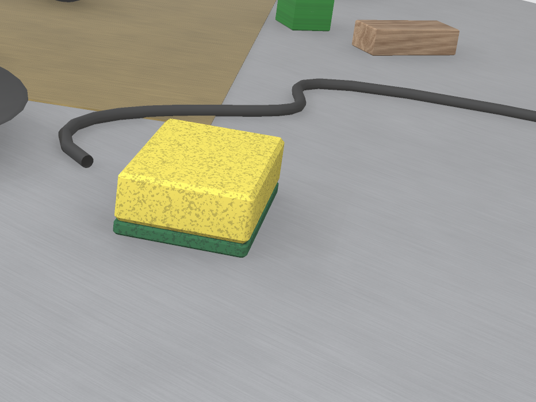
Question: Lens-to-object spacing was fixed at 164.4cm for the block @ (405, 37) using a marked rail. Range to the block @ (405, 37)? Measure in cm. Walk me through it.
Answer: Depth ≈ 164.4 cm (as stated)
There's nothing to calculate: the depth is 164.4 cm.
